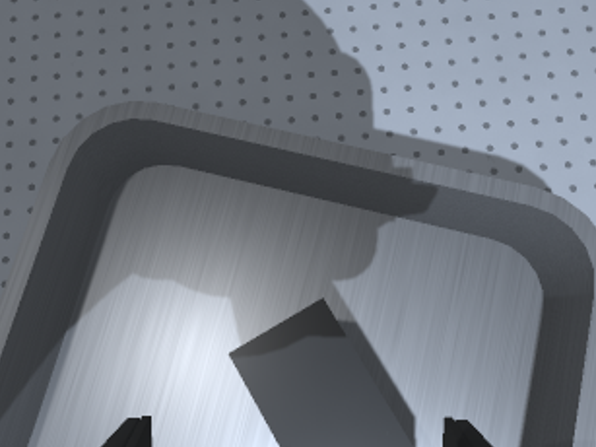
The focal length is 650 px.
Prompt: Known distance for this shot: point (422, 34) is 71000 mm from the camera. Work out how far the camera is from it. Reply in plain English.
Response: About 344 mm, going by the photo. Is 71000 mm a typo?

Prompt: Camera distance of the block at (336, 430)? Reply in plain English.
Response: I'd say 230 mm.

